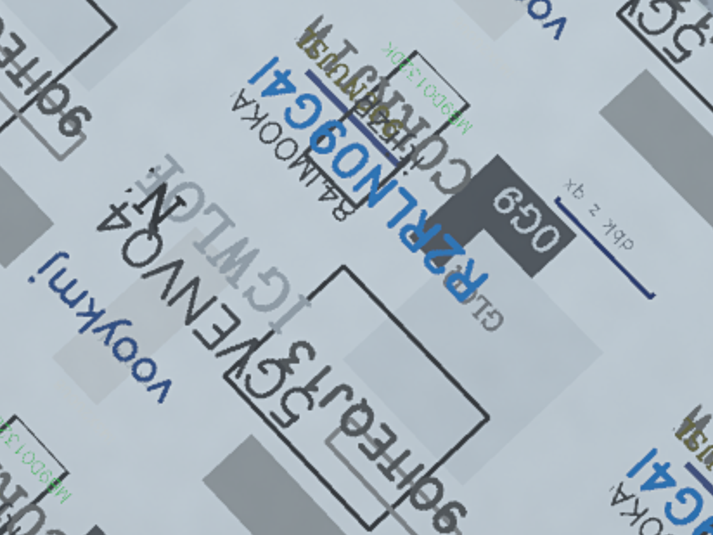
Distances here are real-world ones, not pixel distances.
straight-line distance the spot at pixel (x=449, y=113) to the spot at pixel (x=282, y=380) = 4.4 centimeters
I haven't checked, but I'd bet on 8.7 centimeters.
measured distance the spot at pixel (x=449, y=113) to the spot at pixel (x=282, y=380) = 4.4 centimeters
